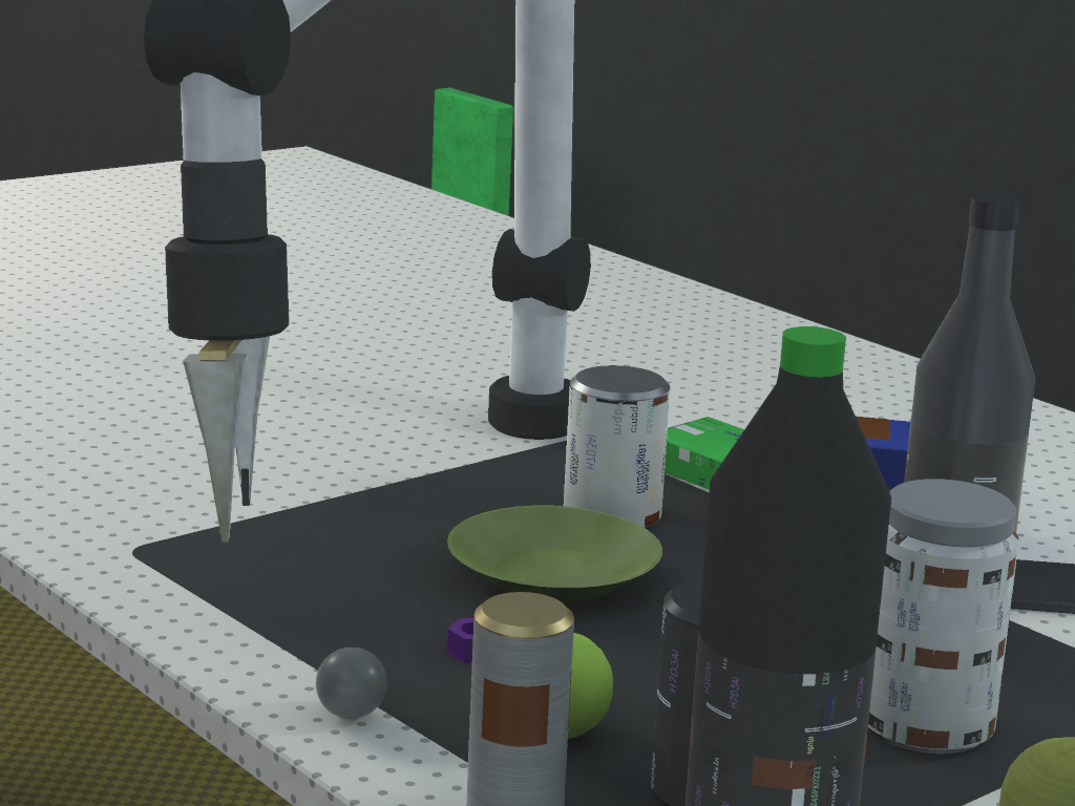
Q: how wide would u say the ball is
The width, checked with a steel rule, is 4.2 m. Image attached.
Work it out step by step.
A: 4.2 m can't be right, so I'll go by the picture.
Distance from the camera ≈ 130.6 cm
Opposite edges: (316, 683), (386, 683)
Apparent span = 386 - 316 = 70 px
Focal length ≈ 2190 px
True span = distance from the camera · apparent span / focal length = 130.6 · 70 / 2190 = 4.2 cm
